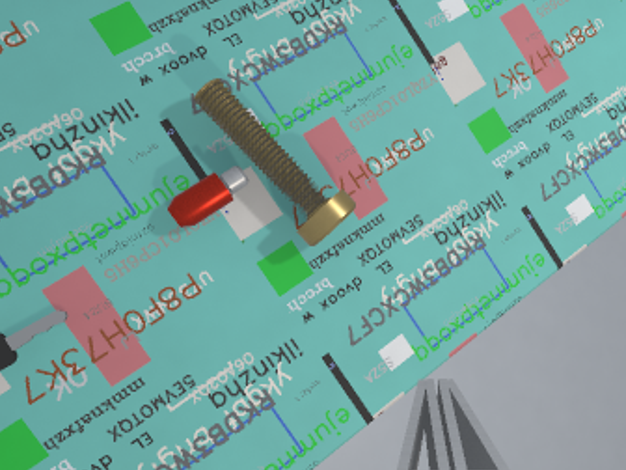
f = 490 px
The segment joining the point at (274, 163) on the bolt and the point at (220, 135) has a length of 0.05 meters.
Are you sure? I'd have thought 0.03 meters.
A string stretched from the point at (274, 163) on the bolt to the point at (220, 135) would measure 0.05 meters.
